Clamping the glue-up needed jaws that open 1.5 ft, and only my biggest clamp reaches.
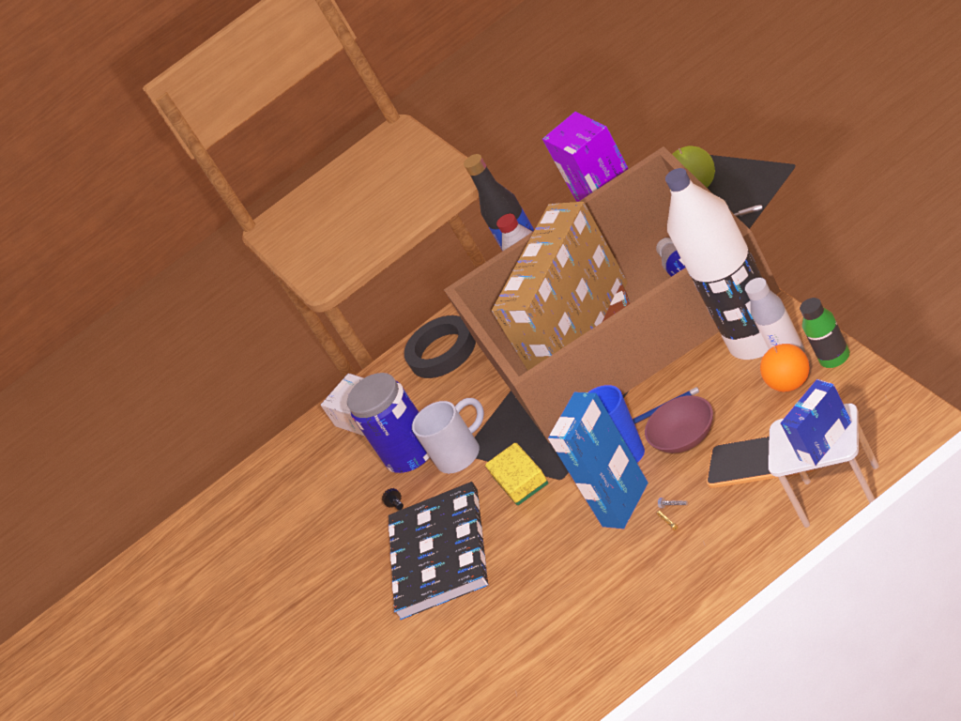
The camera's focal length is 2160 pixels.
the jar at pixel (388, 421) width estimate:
0.3 ft
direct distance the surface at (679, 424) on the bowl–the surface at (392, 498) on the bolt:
1.4 ft
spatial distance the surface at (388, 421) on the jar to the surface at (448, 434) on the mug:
0.3 ft
